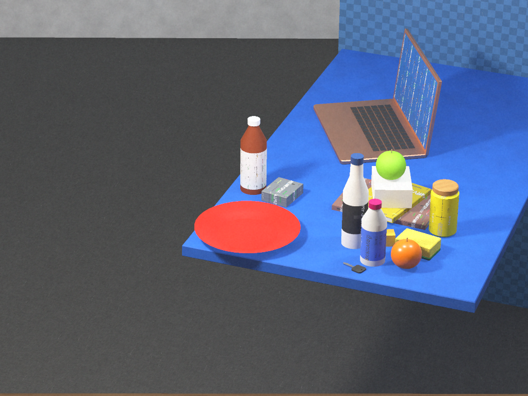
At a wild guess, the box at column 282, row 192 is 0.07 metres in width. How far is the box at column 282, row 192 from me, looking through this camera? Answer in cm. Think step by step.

Real size ~ 8.4 cm
Edges: (265, 187), (298, 196)
Size in the image = sqrt((298 - 265)**2 + (196 - 187)**2) = 34 px
Focal length ~ 1830 px
Depth = focal length * real size / size in the image = 1830 * 8.4 / 34 = 452.1 cm
